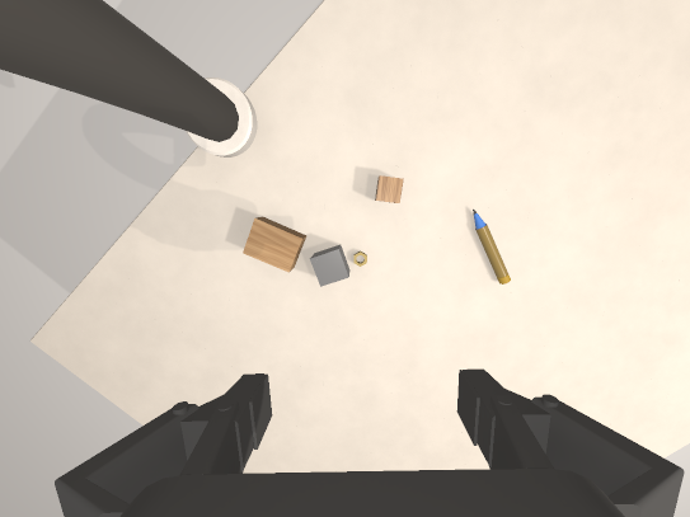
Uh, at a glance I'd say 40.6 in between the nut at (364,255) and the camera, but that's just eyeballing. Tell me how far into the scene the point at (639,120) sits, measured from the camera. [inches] ~13.9 in
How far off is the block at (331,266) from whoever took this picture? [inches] ~14.7 in
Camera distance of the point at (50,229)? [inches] ~44.8 in
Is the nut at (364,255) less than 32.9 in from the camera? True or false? true
